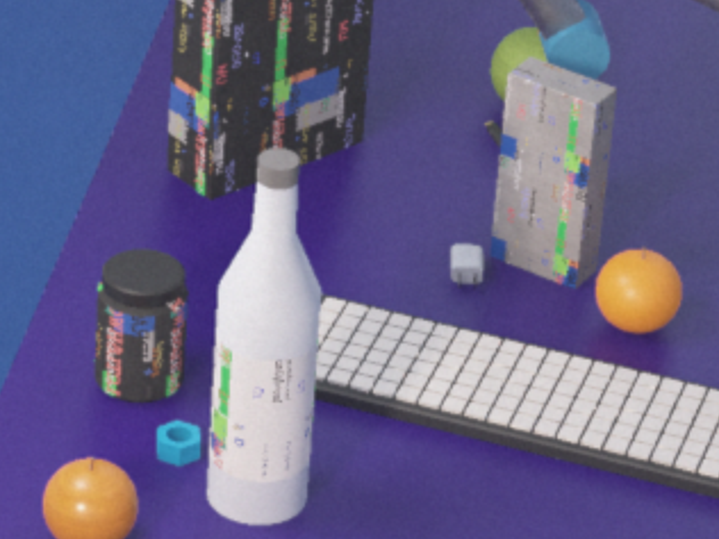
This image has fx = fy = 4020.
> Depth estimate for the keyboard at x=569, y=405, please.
3.18m
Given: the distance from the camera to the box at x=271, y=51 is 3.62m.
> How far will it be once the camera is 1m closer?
2.62m
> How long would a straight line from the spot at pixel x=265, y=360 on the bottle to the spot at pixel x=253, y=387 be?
0.03m
